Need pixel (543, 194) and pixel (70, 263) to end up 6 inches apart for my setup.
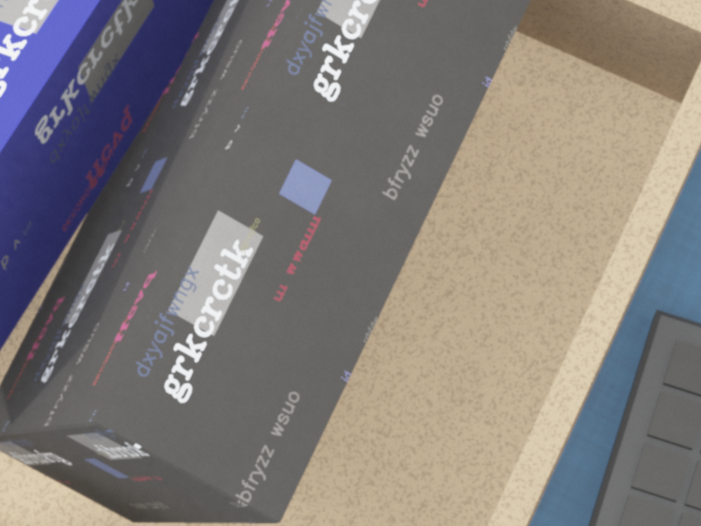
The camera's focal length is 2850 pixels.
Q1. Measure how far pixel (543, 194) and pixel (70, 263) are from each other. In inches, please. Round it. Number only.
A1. 7

